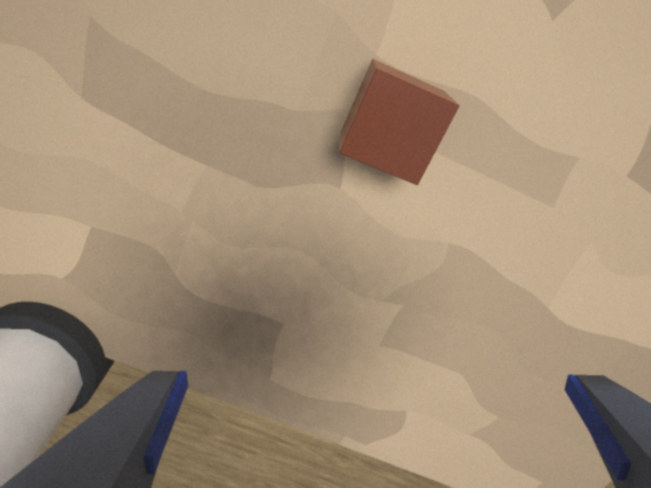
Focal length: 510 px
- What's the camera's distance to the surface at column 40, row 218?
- 32cm
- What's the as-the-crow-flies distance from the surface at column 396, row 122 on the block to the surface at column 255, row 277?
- 14.4cm
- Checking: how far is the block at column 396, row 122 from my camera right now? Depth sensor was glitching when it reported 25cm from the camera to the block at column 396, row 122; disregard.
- 24.2cm
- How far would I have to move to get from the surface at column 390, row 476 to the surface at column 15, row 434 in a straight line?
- 152.8cm
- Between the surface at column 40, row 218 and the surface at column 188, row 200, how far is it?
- 9.7cm
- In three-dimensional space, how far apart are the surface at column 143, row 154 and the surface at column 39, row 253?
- 10.5cm
